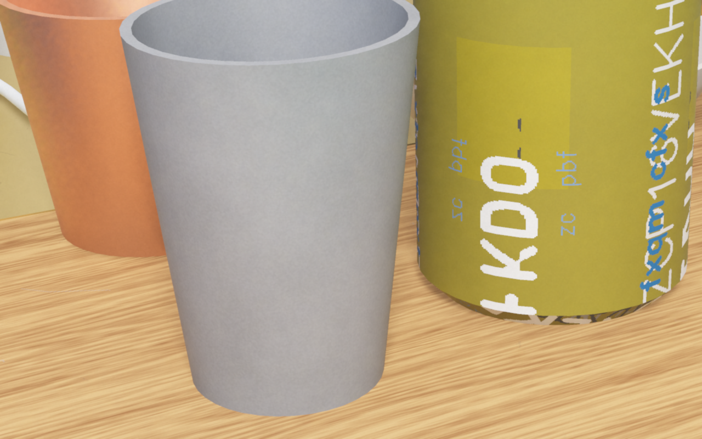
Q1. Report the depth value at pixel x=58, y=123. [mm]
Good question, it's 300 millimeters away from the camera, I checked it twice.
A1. 300 mm.

